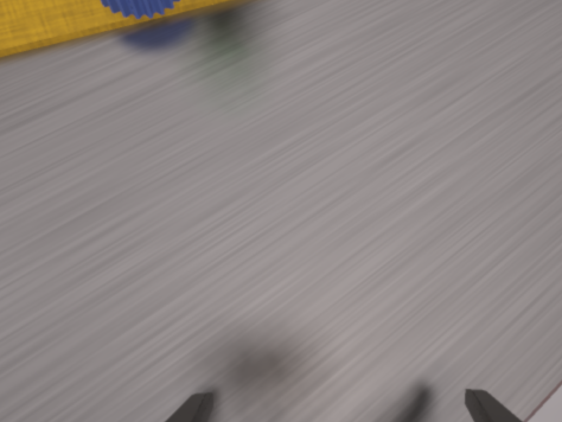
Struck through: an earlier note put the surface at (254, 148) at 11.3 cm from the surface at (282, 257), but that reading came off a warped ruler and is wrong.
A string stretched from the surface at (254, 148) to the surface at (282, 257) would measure 3.8 cm.
